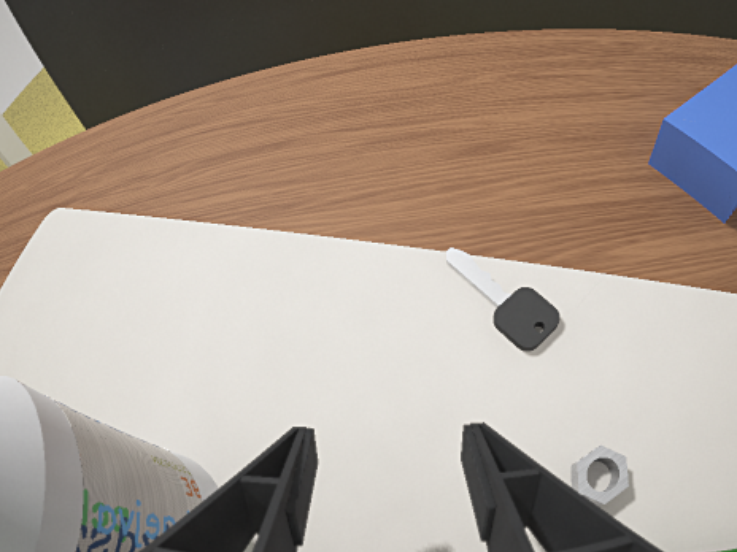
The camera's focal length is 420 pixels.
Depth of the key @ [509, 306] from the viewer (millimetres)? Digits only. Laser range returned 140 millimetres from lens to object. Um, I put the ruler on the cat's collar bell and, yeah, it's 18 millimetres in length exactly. 140
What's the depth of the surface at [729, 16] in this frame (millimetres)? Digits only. 369
